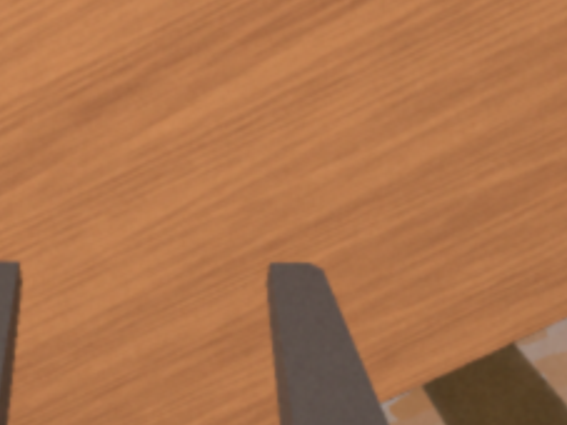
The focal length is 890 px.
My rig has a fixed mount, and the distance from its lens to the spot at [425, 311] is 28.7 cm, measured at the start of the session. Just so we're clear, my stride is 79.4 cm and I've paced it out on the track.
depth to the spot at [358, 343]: 28.7 cm
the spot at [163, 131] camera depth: 24.7 cm
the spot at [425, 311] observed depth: 28.7 cm
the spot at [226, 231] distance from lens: 26.3 cm
